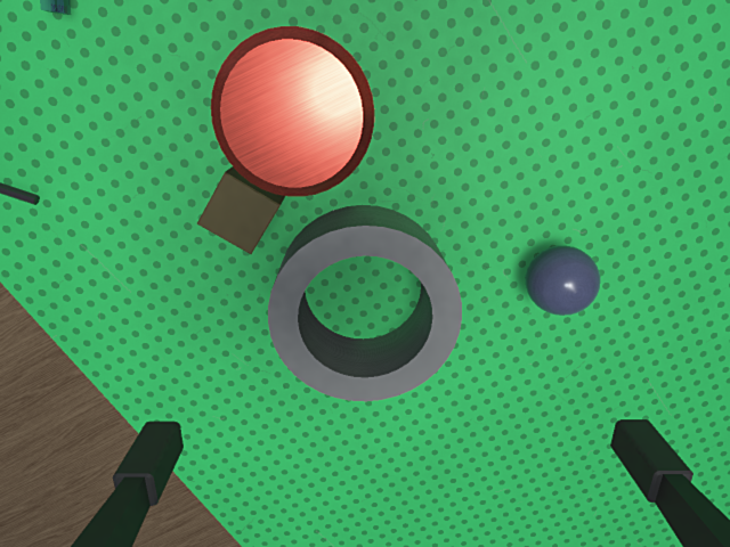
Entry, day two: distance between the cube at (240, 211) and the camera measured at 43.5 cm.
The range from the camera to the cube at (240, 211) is 43.5 cm.
